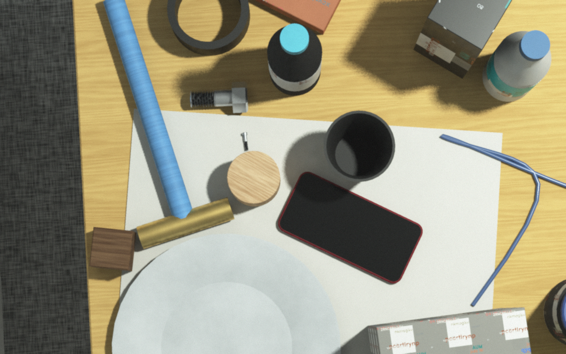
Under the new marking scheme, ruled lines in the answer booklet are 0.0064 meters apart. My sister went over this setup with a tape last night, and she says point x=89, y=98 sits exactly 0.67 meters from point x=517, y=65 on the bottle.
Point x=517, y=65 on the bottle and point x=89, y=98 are 0.67 meters apart.
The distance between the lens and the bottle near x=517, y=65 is 2.36 meters.
